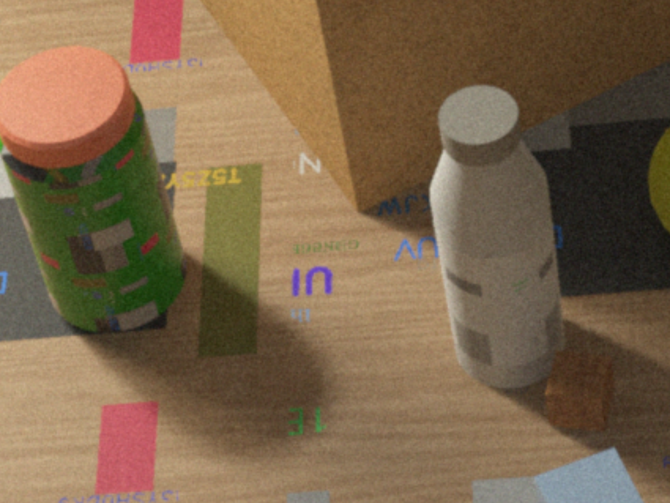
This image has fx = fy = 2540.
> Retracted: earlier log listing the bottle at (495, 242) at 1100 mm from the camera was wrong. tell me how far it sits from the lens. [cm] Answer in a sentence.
In camera coordinates, the bottle at (495, 242) has a depth of 98.5 cm.
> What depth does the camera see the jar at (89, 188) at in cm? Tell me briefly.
The jar at (89, 188) is at a depth of 102.6 cm.
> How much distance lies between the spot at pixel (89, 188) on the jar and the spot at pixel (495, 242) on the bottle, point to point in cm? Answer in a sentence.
A string stretched from the spot at pixel (89, 188) on the jar to the spot at pixel (495, 242) on the bottle would measure 16.8 cm.
